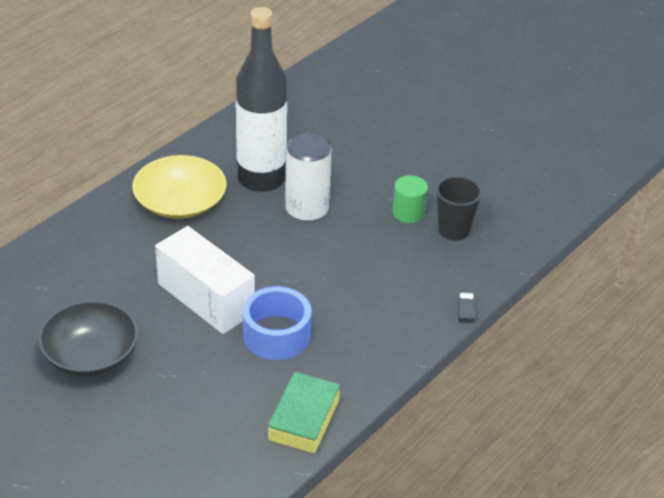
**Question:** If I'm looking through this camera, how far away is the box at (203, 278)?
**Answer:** The depth is 1.81 m.

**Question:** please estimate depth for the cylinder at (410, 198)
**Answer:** Roughly 2 m from the viewpoint.

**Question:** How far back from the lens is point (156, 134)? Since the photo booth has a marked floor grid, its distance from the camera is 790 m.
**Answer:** About 3.65 m, going by the photo. Is 790 m a typo?

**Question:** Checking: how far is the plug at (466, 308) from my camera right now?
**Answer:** 1.88 m, roughly.

